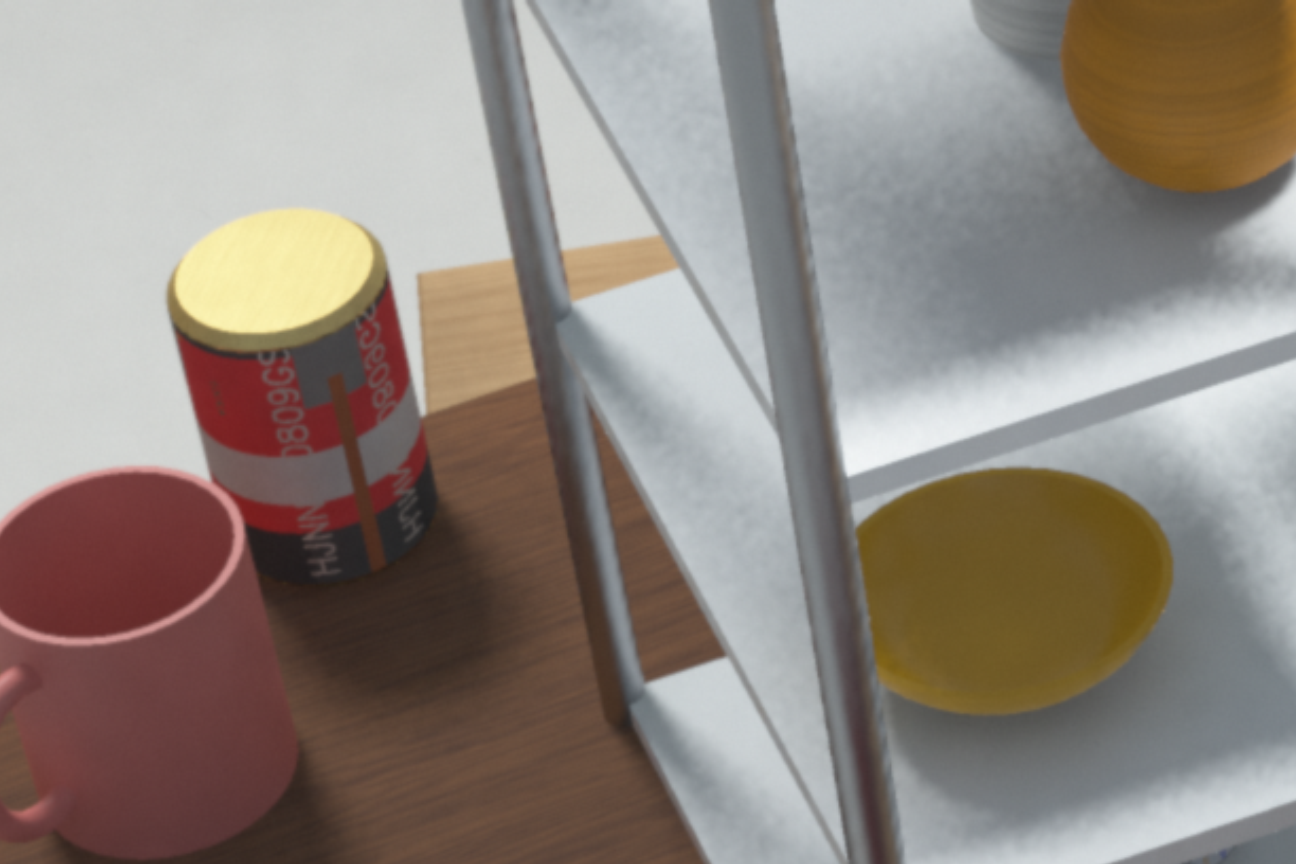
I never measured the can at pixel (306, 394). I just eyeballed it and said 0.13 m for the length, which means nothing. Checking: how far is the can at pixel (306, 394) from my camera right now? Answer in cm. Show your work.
Actual span ≈ 12.7 cm
Opposite edges: (261, 212), (343, 582)
Span in pixels = √((343 − 261)² + (582 − 212)²) = 379 px
Focal length ≈ 5570 px
Distance from the camera = focal length × actual span / span in pixels = 5570 × 12.7 / 379 = 186.6 cm
